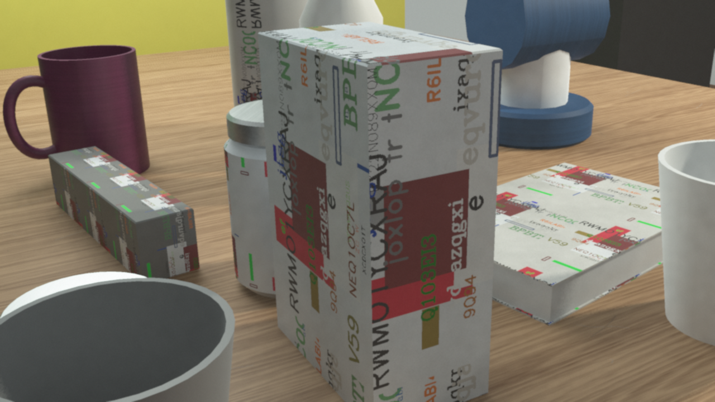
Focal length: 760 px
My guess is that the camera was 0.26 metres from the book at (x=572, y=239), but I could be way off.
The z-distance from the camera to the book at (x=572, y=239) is 0.464 metres.
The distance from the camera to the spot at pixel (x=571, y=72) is 1.081 metres.
